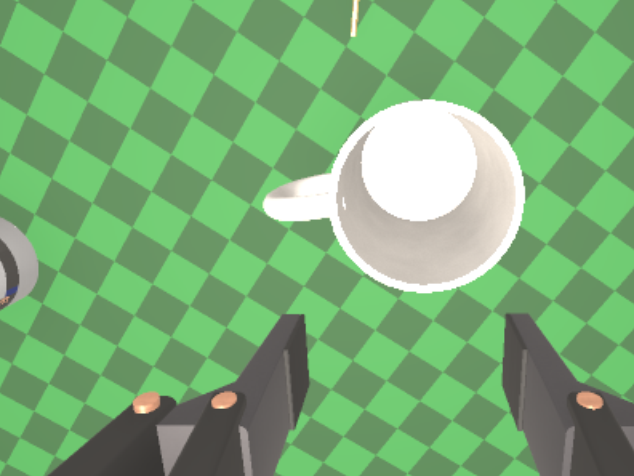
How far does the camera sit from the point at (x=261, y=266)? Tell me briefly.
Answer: The point at (x=261, y=266) is at a depth of 29 cm.
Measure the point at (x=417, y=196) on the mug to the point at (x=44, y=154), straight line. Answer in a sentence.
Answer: The vector from the point at (x=417, y=196) on the mug to the point at (x=44, y=154) has a length of 22 cm.
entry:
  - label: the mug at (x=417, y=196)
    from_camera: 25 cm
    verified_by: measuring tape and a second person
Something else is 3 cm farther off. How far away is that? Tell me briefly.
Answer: That would be 28 cm.
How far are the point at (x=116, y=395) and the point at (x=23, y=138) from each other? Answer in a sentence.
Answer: The straight-line distance between the point at (x=116, y=395) and the point at (x=23, y=138) is 17 cm.
